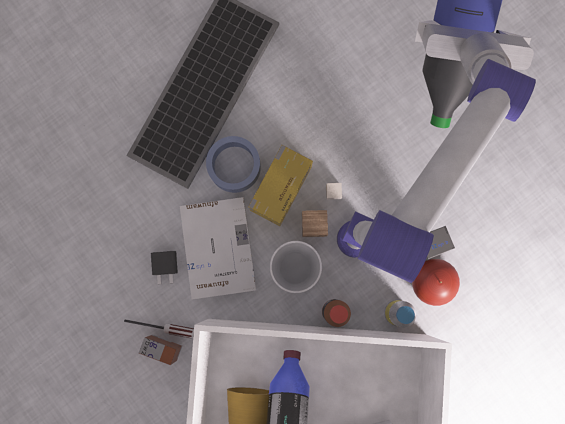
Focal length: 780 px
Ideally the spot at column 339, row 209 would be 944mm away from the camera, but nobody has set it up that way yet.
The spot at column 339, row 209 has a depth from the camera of 1445mm.
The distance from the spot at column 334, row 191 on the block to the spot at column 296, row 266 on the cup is 156mm.
